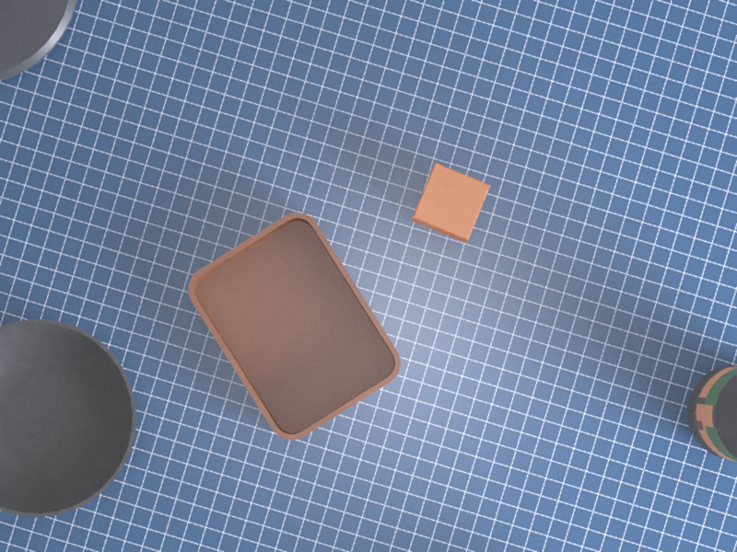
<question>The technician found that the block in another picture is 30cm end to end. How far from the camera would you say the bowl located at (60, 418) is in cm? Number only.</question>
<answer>199</answer>
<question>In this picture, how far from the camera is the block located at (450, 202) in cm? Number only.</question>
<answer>196</answer>
